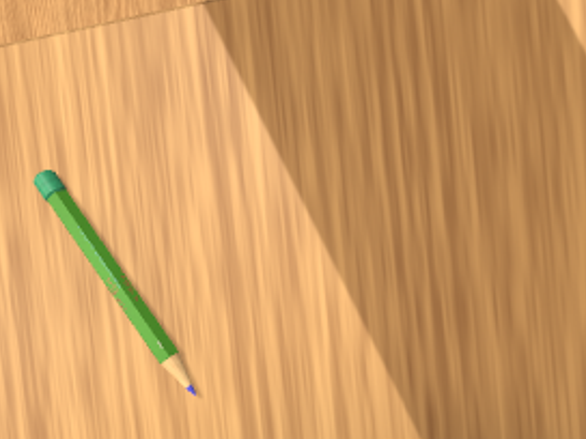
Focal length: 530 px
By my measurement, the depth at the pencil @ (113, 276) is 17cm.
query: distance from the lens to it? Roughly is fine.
17cm.
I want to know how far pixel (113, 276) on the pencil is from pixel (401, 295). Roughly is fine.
It comes to 9cm.
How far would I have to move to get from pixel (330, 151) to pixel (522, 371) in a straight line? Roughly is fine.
Straight line: 9cm.
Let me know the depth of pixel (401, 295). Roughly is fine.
The depth is 16cm.
